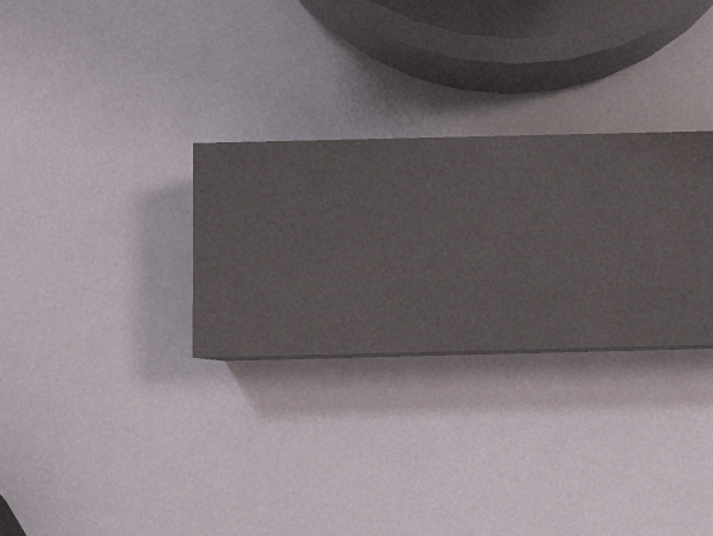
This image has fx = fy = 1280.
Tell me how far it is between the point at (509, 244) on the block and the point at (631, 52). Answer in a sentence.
It comes to 0.05 meters.
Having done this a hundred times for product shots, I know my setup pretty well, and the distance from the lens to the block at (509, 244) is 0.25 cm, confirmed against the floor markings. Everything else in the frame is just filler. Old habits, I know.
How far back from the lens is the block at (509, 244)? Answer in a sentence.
About 0.25 meters, going by the photo. Is 0.25 cm a typo?
